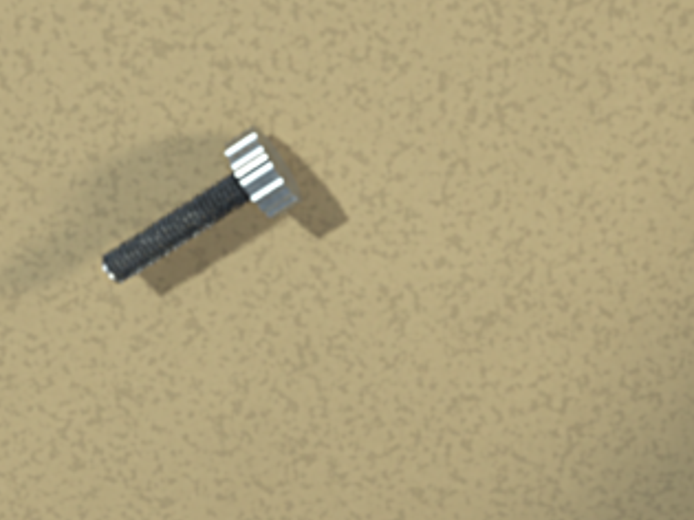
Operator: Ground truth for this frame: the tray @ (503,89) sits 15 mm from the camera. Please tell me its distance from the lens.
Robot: That 15 mm doesn't fit this picture. I'd estimate 14.9 cm.
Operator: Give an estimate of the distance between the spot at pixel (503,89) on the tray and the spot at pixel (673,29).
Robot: About 2.3 cm.
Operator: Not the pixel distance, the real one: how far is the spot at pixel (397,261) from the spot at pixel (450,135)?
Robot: About 1.9 cm.
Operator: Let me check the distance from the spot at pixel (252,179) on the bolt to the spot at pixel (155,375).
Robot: About 3.8 cm.
